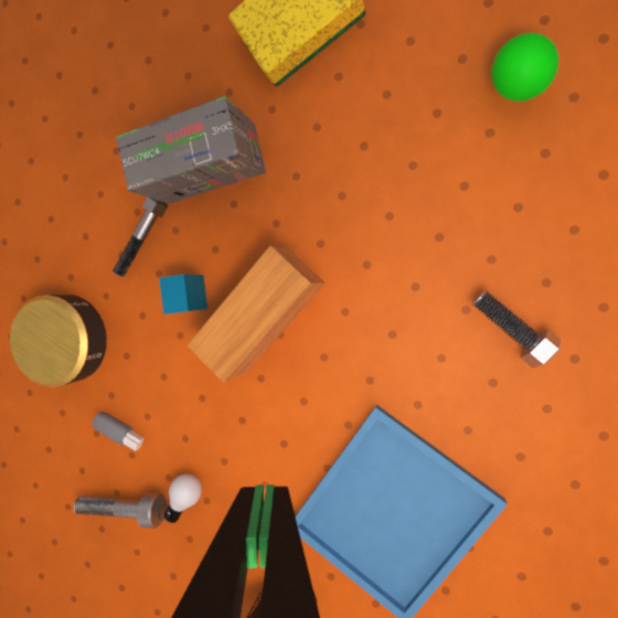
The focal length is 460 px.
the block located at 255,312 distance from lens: 35 centimeters
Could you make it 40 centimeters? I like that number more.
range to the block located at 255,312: 35 centimeters
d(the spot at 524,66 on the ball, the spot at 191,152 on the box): 23.8 centimeters
